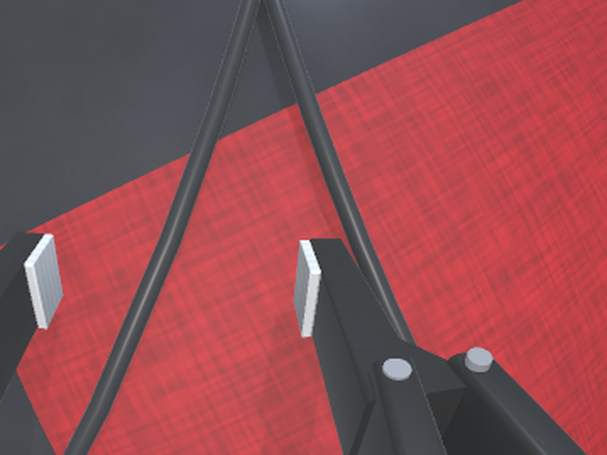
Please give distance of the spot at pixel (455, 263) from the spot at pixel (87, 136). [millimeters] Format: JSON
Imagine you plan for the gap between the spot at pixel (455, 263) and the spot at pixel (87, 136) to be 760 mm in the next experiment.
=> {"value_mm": 114}
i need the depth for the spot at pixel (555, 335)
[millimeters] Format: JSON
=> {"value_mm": 132}
